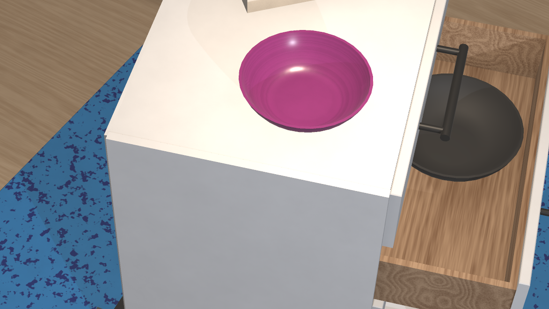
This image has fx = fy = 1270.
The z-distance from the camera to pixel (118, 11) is 10.7 feet.
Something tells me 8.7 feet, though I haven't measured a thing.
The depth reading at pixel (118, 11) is 10.7 feet.
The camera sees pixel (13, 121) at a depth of 9.9 feet.
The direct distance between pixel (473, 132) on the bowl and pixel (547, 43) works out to 0.5 feet.
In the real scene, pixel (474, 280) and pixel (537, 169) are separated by 0.5 feet, point to point.
